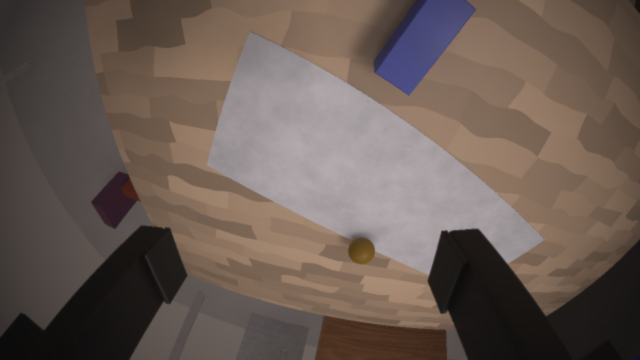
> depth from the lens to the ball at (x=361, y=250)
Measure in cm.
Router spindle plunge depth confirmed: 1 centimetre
Close to 36.8 centimetres.
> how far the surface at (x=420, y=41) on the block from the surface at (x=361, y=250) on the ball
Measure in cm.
Roughly 29.3 centimetres.
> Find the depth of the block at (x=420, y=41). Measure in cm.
It's 16.8 centimetres away.
